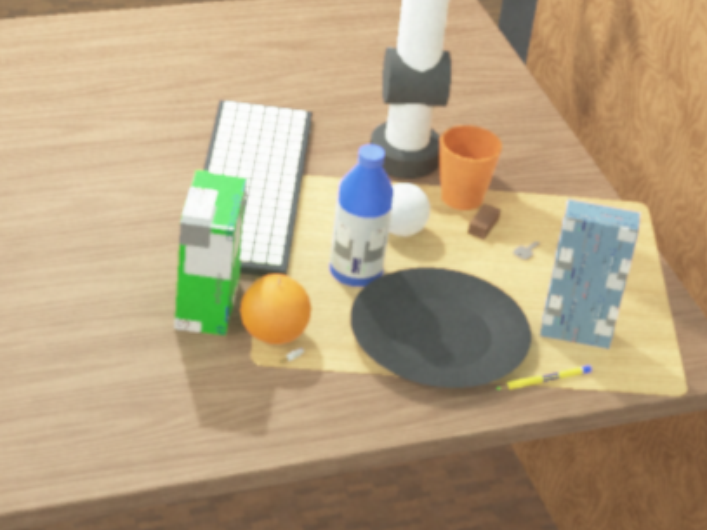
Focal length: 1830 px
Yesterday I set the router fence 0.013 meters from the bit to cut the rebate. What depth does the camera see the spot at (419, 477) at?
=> 3.25 meters
